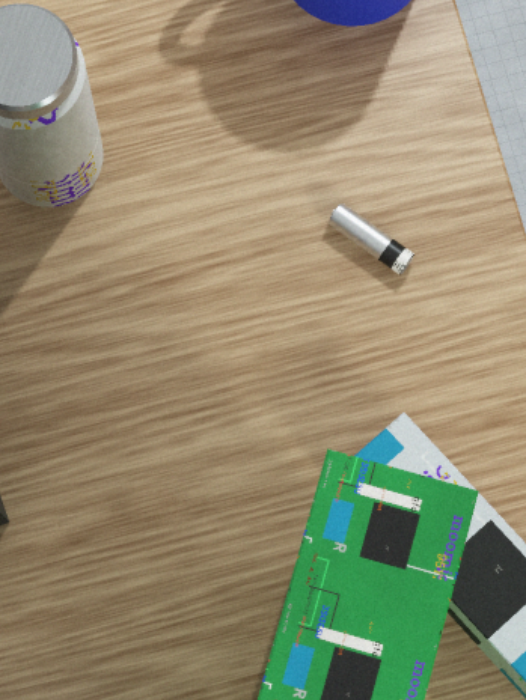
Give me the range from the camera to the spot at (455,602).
Approximately 91.3 cm.
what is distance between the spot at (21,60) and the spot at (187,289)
Just about 18.2 cm.
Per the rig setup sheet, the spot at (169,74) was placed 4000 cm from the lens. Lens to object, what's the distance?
About 102.1 cm, going by the photo. Is 4000 cm a typo?
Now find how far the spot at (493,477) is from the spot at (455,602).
That's roughly 8.7 cm.
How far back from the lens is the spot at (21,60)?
Roughly 86.4 cm.
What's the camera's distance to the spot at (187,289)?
Looks like 99.2 cm.
